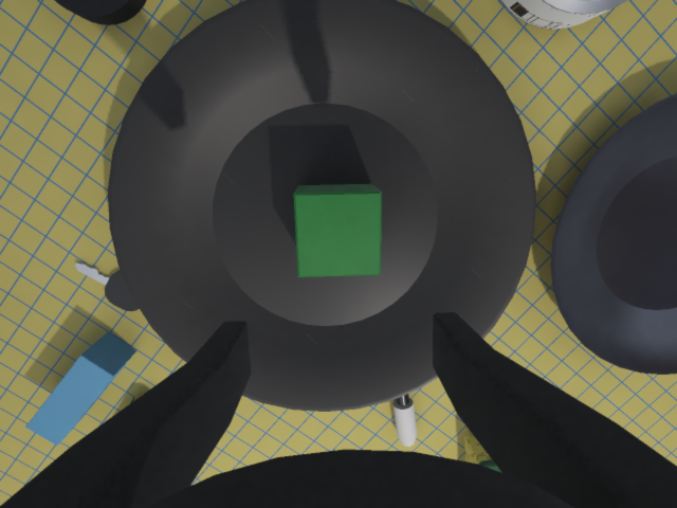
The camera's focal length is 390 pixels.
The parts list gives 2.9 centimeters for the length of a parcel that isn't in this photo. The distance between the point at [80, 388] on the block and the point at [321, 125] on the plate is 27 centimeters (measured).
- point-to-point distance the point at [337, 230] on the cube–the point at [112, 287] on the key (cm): 19.7
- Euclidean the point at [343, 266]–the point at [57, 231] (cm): 22.9
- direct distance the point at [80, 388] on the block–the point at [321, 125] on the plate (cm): 27
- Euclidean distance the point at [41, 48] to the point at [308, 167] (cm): 20
